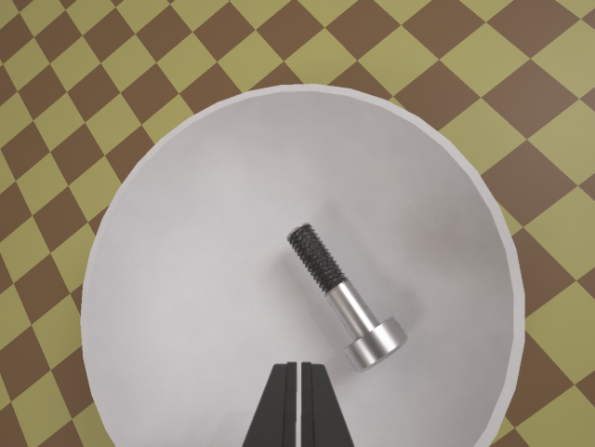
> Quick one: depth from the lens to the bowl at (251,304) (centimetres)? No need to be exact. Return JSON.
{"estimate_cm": 17}
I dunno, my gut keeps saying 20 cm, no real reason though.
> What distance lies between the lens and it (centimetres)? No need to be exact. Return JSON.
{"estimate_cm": 17}
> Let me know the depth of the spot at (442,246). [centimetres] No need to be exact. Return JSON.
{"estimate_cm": 14}
